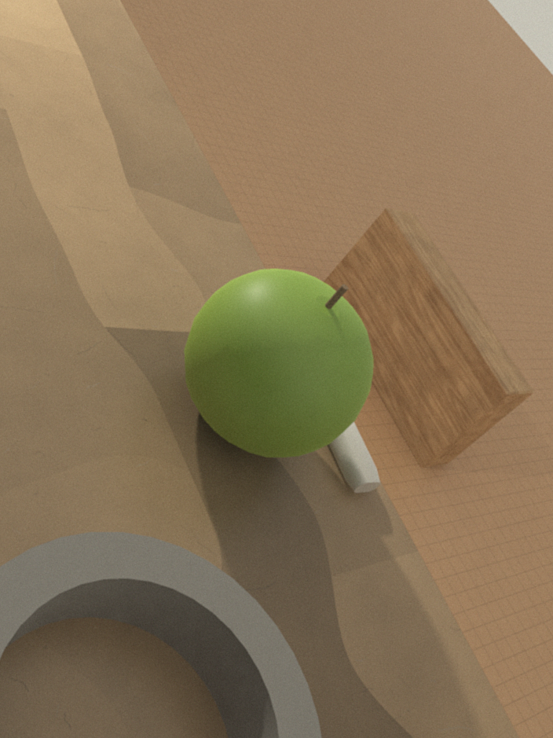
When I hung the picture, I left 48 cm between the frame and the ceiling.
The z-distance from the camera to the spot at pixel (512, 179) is 340 cm.
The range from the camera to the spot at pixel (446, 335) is 178 cm.
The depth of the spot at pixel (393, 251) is 189 cm.
